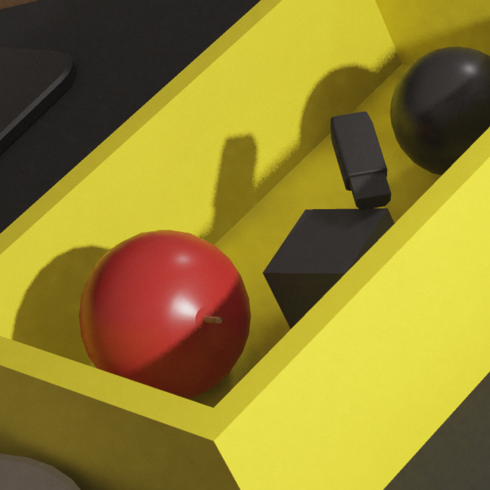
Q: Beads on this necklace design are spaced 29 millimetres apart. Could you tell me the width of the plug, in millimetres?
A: 19
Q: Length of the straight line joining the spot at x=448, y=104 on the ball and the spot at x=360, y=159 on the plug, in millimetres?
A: 52
